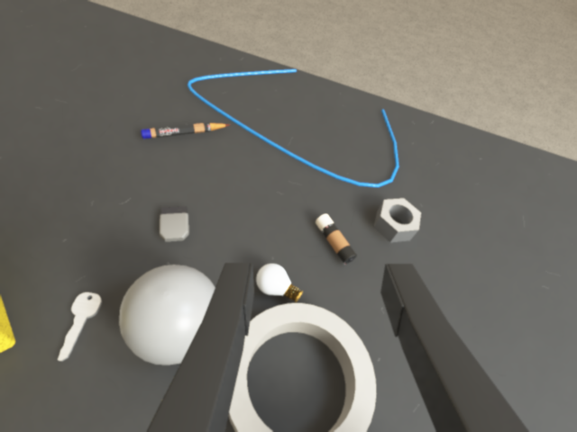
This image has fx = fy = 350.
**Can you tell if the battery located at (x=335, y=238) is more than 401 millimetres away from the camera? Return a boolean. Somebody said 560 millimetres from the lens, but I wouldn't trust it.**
False.

